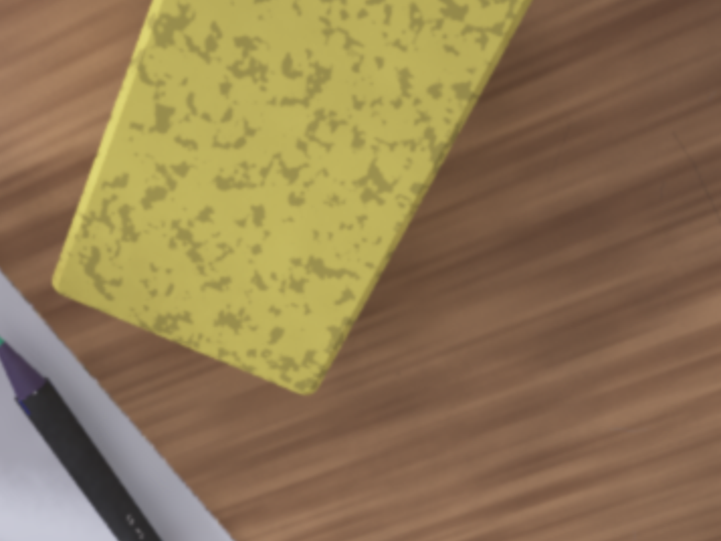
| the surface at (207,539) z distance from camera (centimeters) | 24.2 |
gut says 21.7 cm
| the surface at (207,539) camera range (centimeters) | 24.2 |
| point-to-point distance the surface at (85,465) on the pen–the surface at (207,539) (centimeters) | 4.9 |
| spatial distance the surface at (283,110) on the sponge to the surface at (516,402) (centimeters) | 11.6 |
